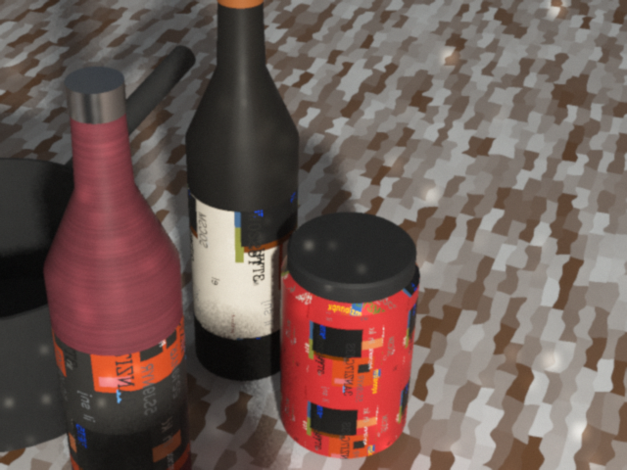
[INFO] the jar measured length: 17 centimetres
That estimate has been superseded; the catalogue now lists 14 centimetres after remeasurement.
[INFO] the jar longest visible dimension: 14 centimetres
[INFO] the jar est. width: 7 centimetres
